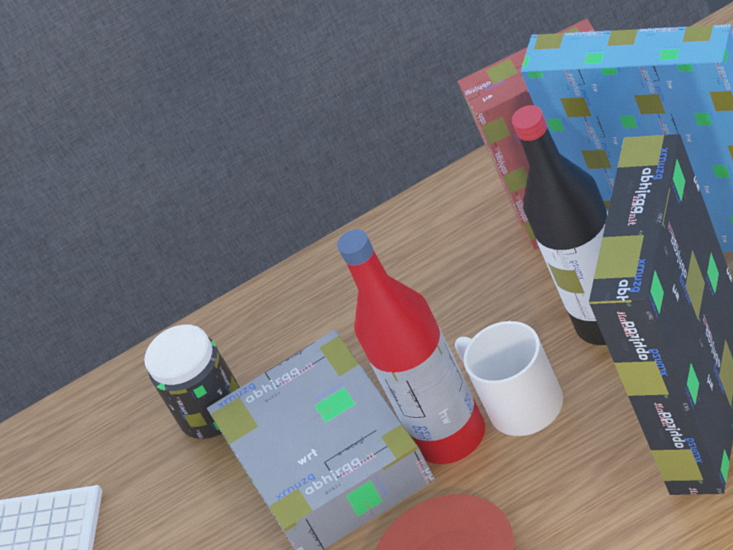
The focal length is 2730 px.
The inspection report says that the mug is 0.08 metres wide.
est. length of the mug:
0.12 metres
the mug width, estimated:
0.08 metres
